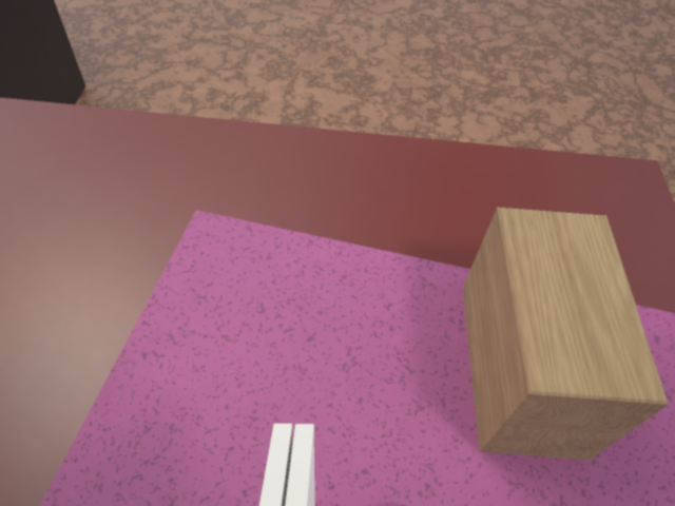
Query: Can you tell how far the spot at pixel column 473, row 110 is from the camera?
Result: 73 inches
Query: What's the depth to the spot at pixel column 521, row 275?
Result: 9 inches
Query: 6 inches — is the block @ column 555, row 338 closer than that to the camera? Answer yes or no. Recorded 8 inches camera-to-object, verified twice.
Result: no
